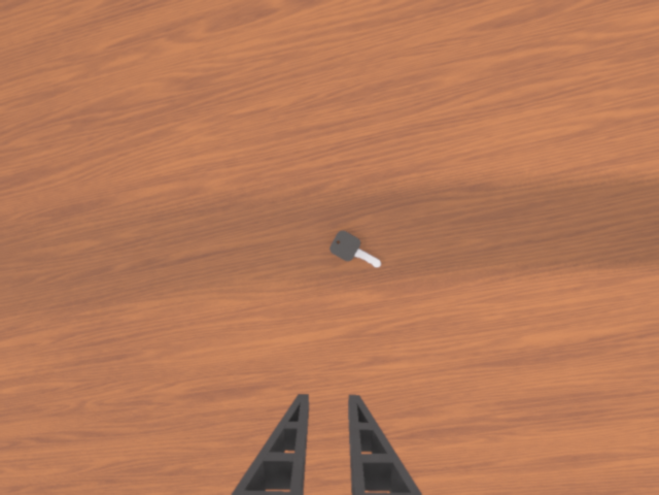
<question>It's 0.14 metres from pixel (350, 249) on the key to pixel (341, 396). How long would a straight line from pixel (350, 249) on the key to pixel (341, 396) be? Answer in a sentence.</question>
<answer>Between pixel (350, 249) on the key and pixel (341, 396), the distance is 0.14 metres.</answer>
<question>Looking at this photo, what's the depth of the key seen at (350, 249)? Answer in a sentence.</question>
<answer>The key seen at (350, 249) sits 0.309 metres from the camera.</answer>
